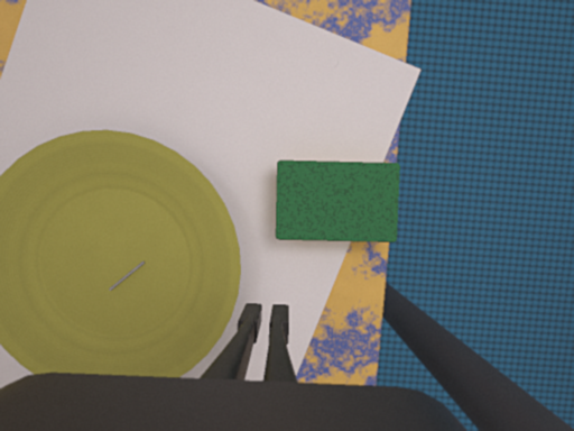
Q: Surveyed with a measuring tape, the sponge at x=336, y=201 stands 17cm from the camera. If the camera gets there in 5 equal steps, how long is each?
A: 3.4cm.
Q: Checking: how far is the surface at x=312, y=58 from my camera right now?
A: Approx. 18.8cm.
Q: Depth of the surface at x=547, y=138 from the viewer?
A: Approx. 88cm.
